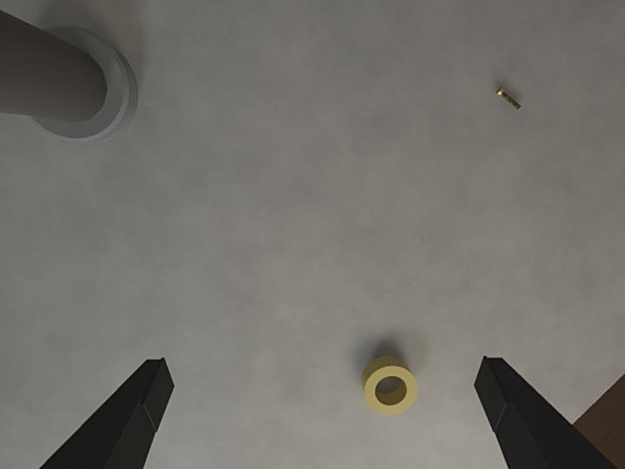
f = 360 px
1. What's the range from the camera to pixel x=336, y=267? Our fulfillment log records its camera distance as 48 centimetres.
48 centimetres.
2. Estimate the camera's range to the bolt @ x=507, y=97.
44.4 centimetres.
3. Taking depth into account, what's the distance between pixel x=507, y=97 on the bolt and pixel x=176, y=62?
40.3 centimetres.
